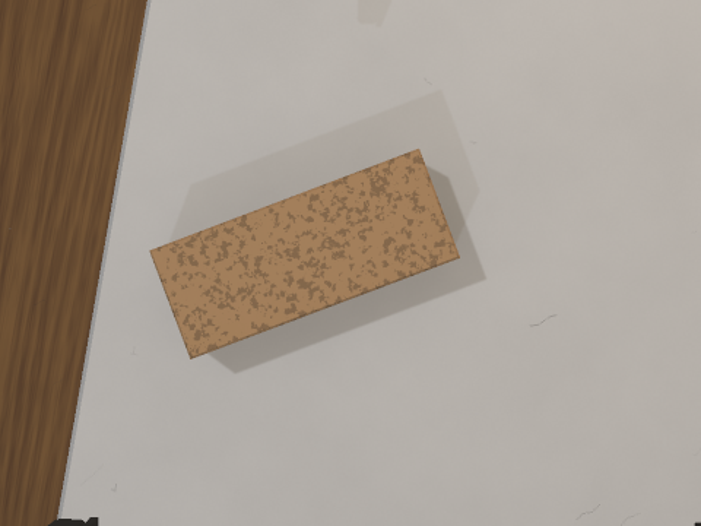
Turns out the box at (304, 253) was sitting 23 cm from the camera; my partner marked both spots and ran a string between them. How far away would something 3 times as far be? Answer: 69 cm
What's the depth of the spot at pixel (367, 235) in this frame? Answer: 23 cm
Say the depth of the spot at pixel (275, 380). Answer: 25.3 cm
